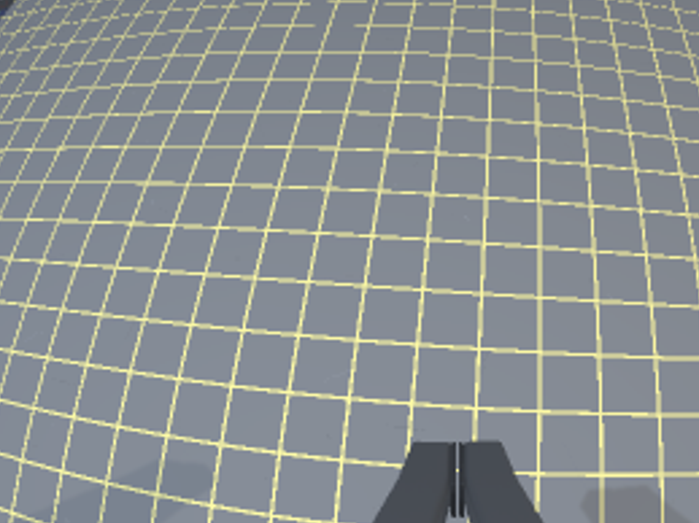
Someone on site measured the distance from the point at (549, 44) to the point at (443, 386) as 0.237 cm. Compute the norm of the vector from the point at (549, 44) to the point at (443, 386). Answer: 0.237 cm can't be right. It looks like about 0.237 meters.
